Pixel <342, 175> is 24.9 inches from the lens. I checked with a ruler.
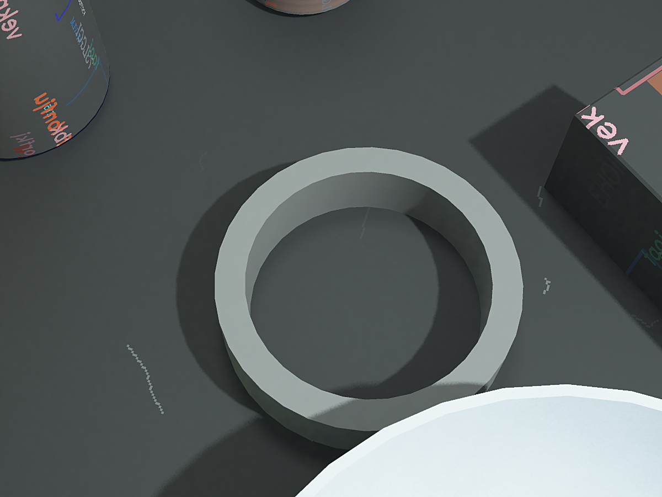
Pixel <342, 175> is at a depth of 24.9 inches.
